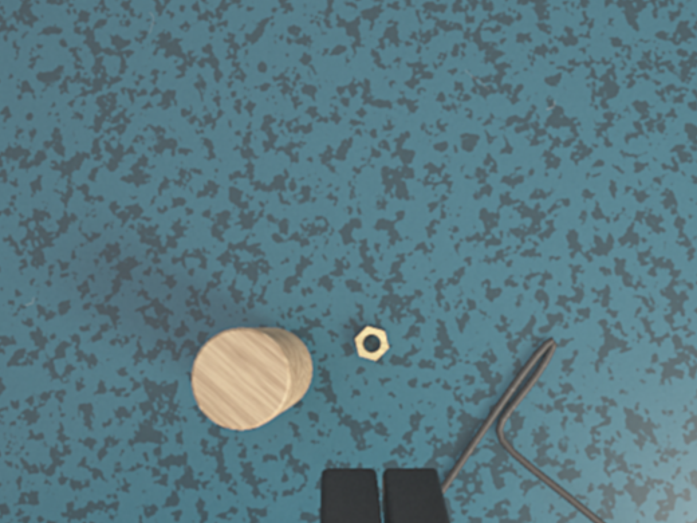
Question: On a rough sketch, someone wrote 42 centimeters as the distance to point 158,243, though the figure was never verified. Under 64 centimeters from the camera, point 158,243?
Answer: yes

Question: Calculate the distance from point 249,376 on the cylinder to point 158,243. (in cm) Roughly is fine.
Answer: around 13 centimeters

